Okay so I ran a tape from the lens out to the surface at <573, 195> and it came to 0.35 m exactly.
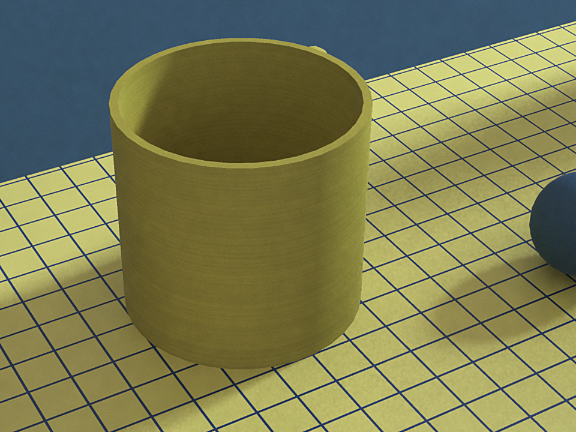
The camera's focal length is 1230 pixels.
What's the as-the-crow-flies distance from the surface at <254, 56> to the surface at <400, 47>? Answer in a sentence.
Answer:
The straight-line distance between the surface at <254, 56> and the surface at <400, 47> is 0.494 m.
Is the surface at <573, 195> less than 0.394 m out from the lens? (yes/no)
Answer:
Yes.
